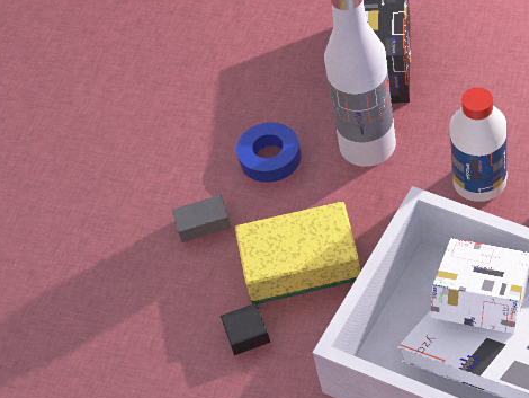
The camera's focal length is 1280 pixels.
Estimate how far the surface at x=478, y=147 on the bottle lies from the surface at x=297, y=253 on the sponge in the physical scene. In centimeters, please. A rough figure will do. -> 20 cm
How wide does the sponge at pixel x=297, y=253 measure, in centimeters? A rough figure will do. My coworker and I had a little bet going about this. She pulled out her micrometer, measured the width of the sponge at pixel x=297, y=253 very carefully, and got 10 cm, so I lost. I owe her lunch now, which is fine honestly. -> 10 cm
